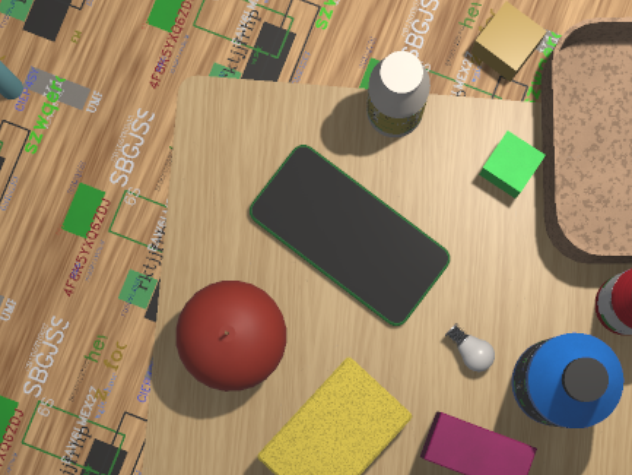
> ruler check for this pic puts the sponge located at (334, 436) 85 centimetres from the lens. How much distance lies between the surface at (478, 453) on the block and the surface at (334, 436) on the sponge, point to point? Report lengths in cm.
9
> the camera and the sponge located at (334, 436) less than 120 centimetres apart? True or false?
true
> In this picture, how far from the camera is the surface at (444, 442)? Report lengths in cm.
83
